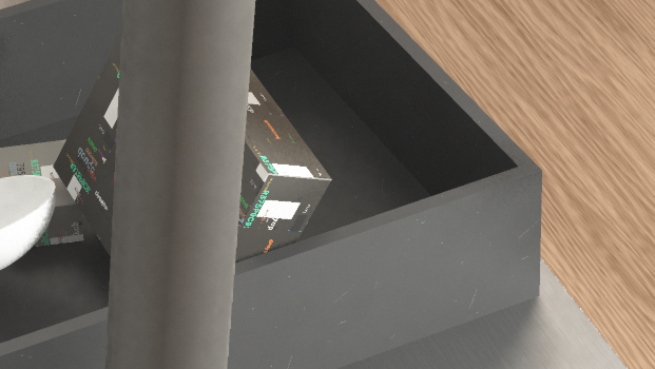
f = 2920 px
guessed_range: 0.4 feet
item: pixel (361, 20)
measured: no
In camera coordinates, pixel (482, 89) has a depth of 11.6 feet.
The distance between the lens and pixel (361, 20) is 7.7 feet.
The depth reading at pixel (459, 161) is 7.4 feet.
